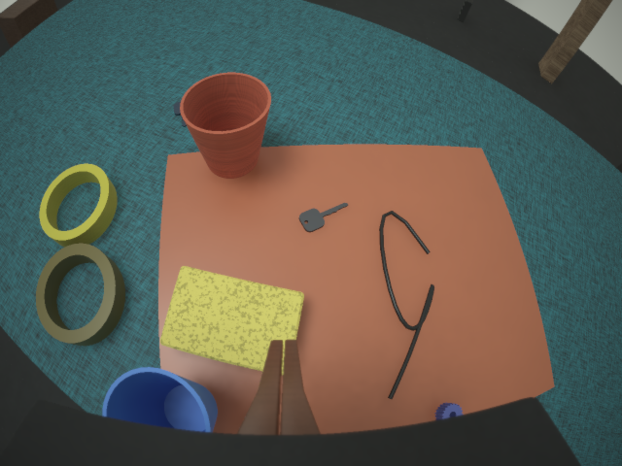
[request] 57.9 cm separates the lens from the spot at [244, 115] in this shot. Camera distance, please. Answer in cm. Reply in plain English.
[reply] The distance between the lens and the spot at [244, 115] is 57.9 cm.
